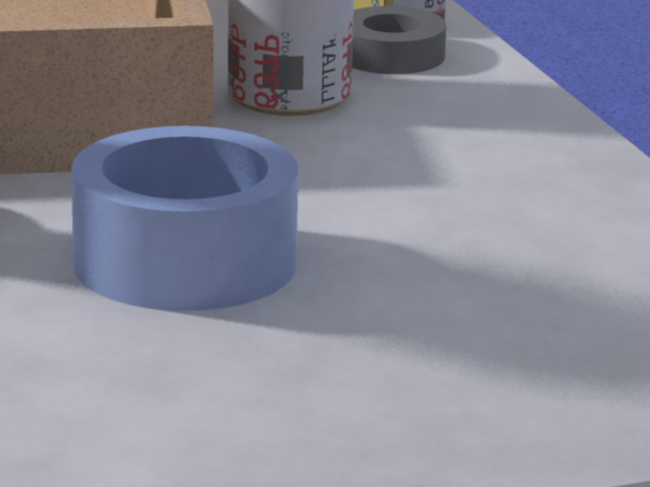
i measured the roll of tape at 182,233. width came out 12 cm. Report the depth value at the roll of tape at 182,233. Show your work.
Actual size ≈ 12.0 cm (as stated)
Opposite edges: (72, 218), (297, 218)
Size in pixels = 297 − 72 = 225 px
Focal length ≈ 2780 px
Depth = focal length × actual size ÷ size in pixels = 2780 × 12.0 ÷ 225 = 148.3 cm
